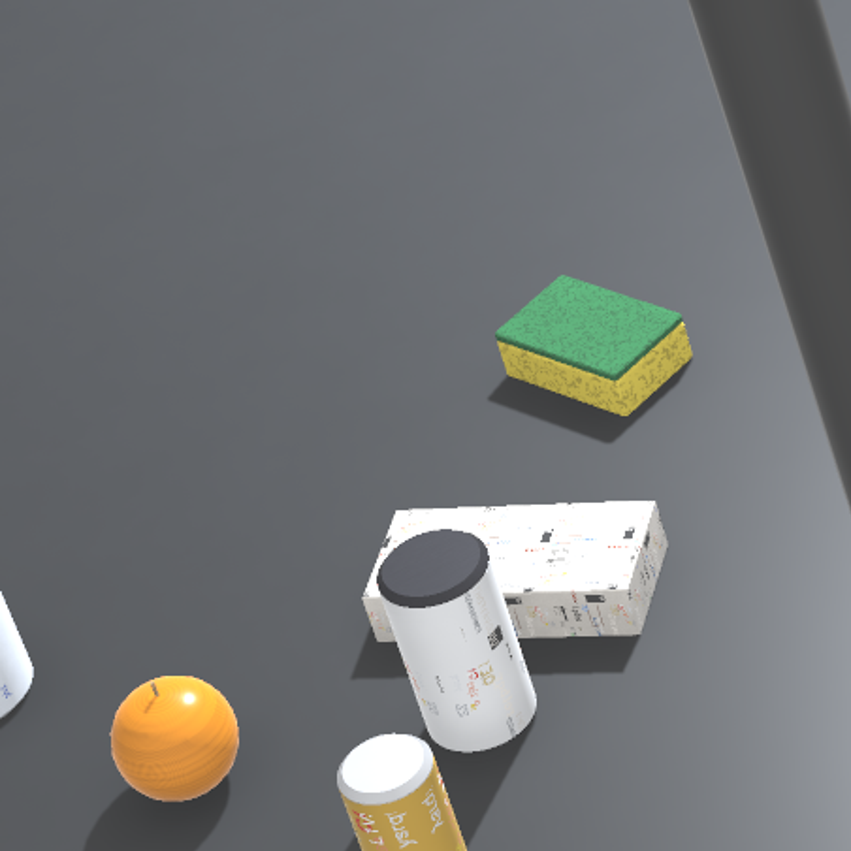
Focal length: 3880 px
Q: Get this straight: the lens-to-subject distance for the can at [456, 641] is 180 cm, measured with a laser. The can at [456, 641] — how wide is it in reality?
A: In reality, the can at [456, 641] is 5 cm wide.
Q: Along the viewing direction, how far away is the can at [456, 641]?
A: The can at [456, 641] has a depth from the camera of 180 cm.
